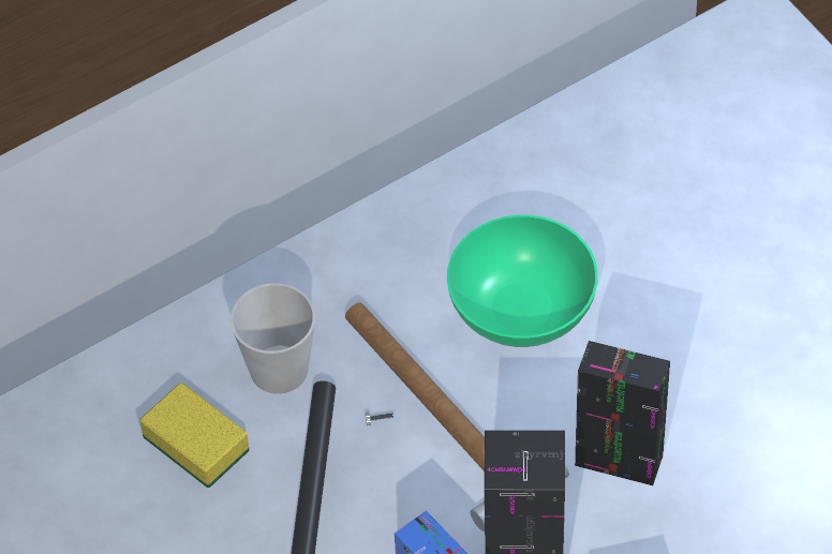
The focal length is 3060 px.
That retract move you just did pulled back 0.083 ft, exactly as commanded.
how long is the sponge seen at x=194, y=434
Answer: 0.4 ft
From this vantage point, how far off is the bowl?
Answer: 11 ft
